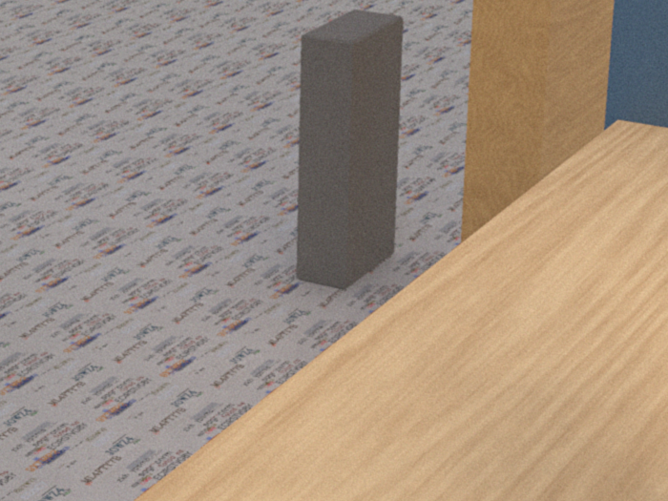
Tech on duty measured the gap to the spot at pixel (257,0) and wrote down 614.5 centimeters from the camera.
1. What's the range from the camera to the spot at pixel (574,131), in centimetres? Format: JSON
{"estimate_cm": 299.7}
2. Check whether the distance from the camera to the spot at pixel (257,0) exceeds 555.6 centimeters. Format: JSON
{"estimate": true}
